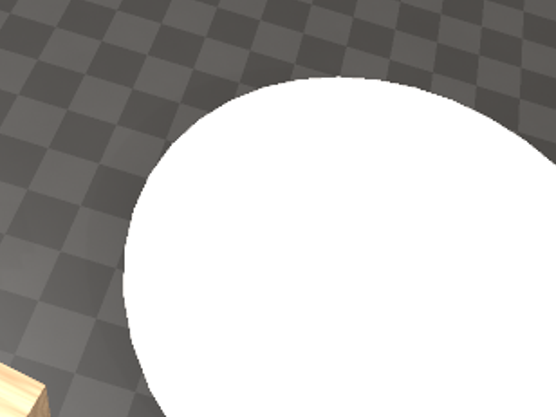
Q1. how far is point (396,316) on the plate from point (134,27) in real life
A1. ~172 mm

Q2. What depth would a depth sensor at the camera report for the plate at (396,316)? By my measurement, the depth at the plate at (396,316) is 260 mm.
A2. Based on your figure, 260 mm.

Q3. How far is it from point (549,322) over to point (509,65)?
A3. It comes to 141 mm.

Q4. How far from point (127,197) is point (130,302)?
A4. I get 61 mm.

